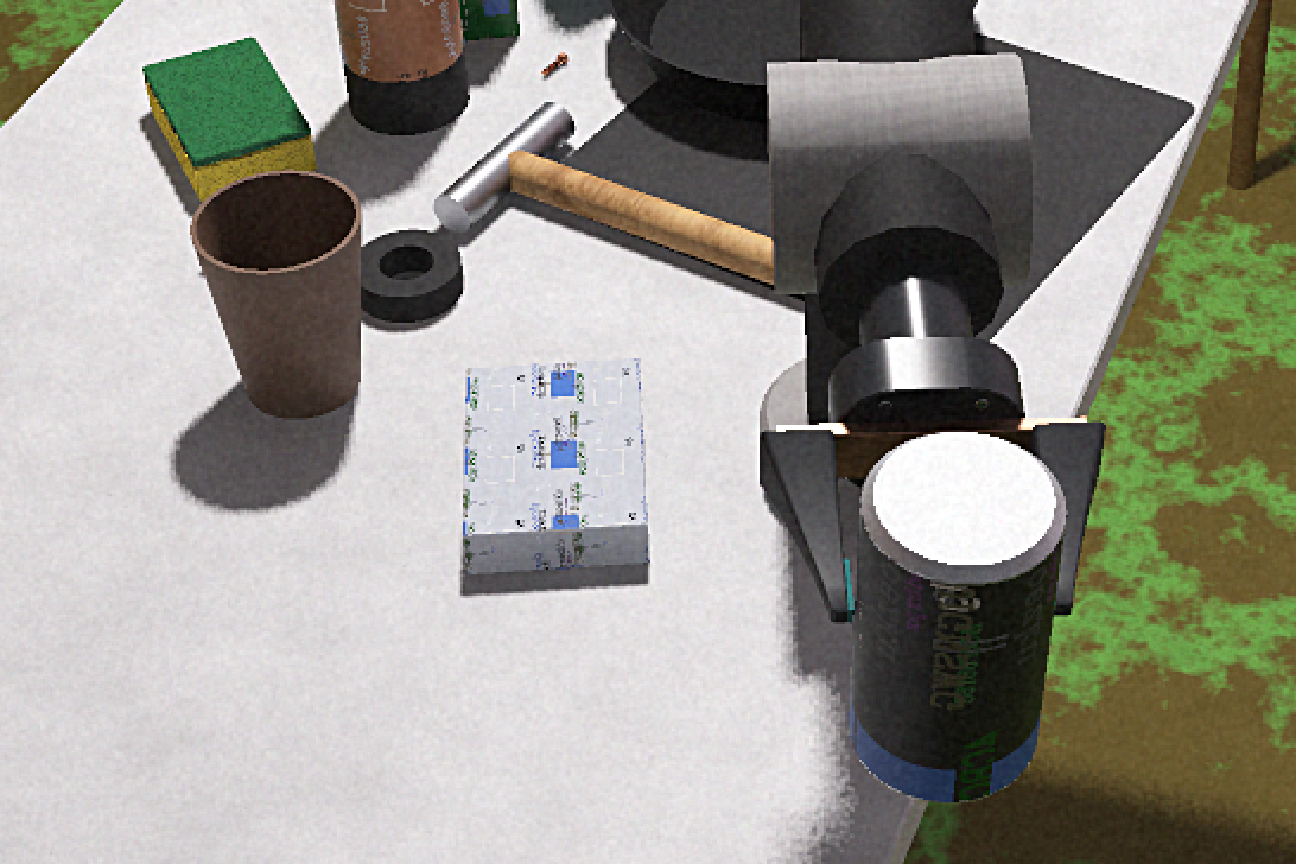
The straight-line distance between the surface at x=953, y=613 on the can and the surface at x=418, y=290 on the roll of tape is 29.6 in.
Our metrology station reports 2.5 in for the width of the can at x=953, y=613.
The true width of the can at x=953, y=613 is 2.5 in.
